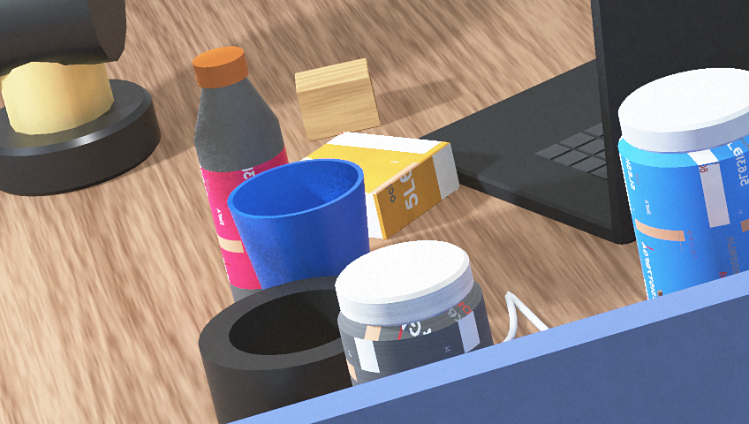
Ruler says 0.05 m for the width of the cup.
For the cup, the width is 0.05 m.
